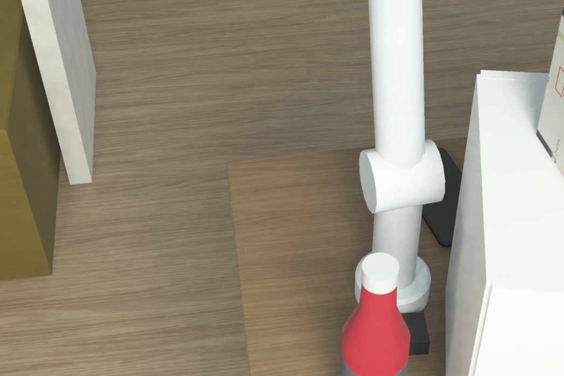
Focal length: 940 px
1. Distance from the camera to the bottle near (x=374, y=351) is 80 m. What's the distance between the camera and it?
I think there's been a mix-up: it looks like 80 cm, not 80 m.
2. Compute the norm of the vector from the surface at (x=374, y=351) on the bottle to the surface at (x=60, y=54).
126 cm.
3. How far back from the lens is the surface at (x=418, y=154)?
88 cm.
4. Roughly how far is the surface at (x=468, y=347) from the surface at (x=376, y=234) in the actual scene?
22 cm.
